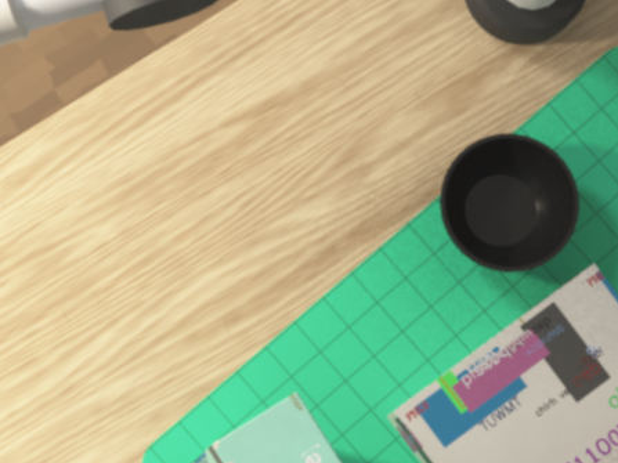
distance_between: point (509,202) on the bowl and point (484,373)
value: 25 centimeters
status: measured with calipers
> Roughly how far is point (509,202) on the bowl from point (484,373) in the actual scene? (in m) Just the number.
0.25
